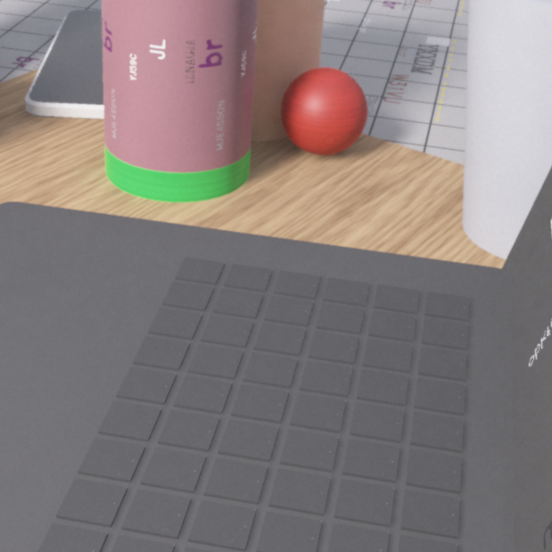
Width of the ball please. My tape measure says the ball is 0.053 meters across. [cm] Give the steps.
True size ≈ 5.3 cm (as stated)
Answer: 5.3 cm
